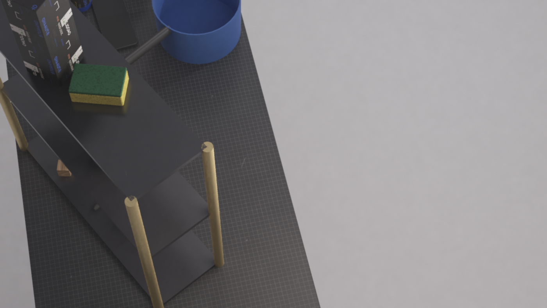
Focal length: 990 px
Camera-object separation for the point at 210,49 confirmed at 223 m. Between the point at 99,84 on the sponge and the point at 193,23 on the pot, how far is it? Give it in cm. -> My estimate is 72 cm.
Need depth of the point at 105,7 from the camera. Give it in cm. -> Estimated at 234 cm.
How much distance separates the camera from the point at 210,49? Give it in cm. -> It looks closer to 223 cm, so I'd double-check that 223 m.
